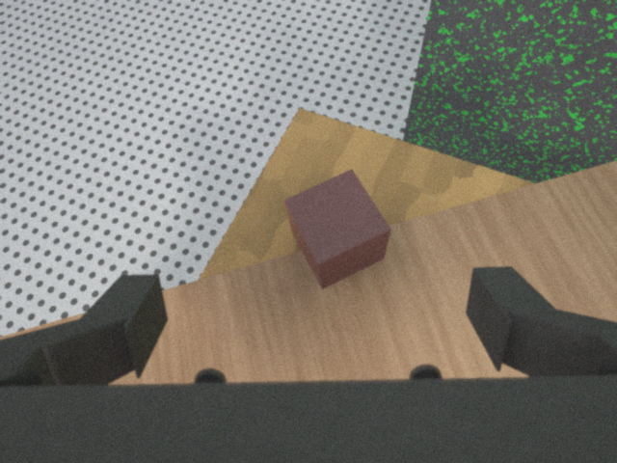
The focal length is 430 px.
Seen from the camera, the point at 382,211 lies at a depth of 7.7 in.
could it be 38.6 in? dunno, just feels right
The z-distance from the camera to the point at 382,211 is 7.7 in.
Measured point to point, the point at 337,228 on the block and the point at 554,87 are 21.3 in apart.
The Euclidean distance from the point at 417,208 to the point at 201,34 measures 48.3 in.
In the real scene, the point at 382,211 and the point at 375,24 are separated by 45.6 in, point to point.
